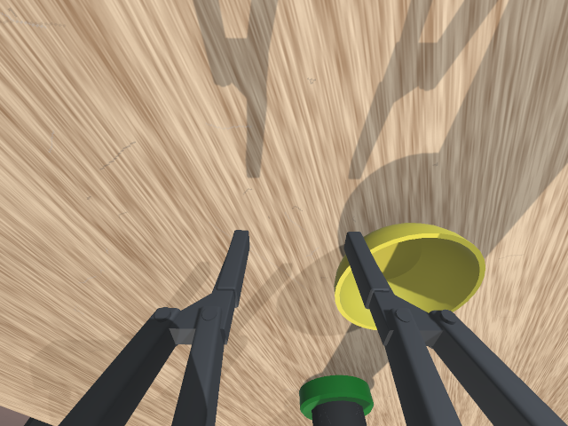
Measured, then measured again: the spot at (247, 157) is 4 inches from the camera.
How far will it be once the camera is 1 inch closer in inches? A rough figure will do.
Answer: 3 inches.
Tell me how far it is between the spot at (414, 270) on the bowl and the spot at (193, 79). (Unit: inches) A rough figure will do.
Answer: Approx. 6 inches.
